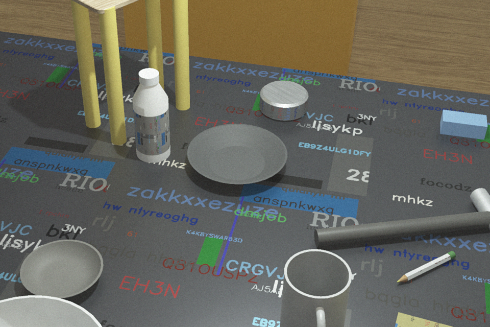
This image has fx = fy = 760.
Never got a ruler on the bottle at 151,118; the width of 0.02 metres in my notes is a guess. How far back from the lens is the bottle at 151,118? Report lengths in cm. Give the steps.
Physical size ≈ 5.4 cm
Edge pixels: (134, 116), (168, 114)
Size in the image = sqrt((168 - 134)^2 + (116 - 114)^2) = 34 px
Distance from the camera = focal length * physical size / size in the image = 760 * 5.4 / 34 = 120.7 cm
